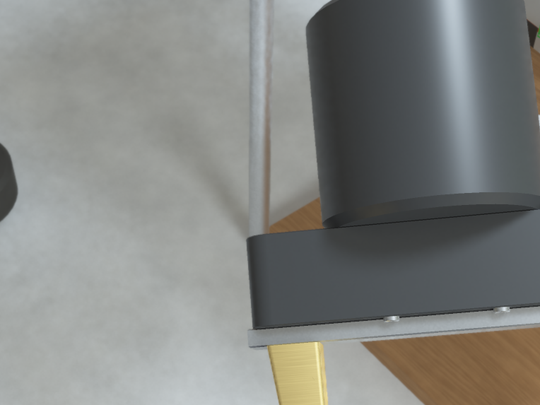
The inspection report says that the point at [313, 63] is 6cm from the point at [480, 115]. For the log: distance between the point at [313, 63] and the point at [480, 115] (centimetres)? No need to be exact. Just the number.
6

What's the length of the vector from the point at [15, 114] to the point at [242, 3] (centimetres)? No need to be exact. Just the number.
24

